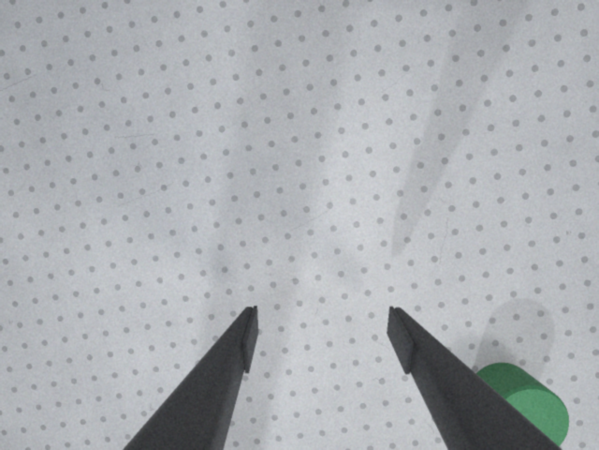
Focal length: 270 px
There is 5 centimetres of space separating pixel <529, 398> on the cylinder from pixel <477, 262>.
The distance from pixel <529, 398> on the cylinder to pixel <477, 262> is 5 centimetres.
